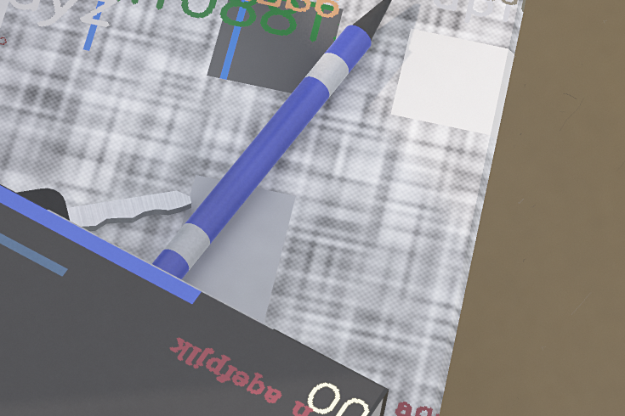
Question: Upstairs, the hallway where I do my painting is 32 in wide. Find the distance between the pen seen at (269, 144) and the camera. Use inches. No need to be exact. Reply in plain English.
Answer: The pen seen at (269, 144) is at a depth of 32 in.

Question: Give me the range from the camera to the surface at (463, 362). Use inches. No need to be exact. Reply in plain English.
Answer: The surface at (463, 362) sits 60 in from the camera.

